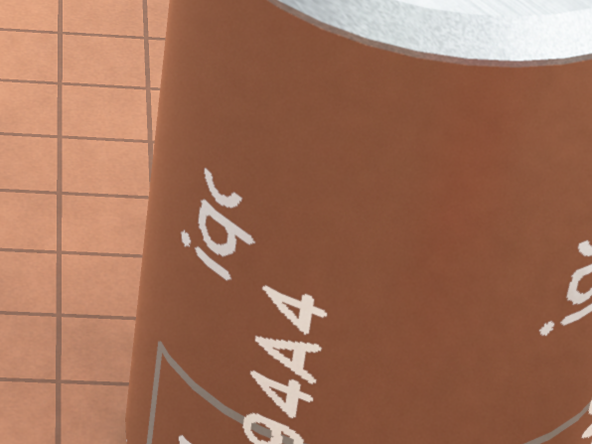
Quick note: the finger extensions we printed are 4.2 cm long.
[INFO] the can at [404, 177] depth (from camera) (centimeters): 35
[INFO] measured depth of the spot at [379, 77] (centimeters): 34
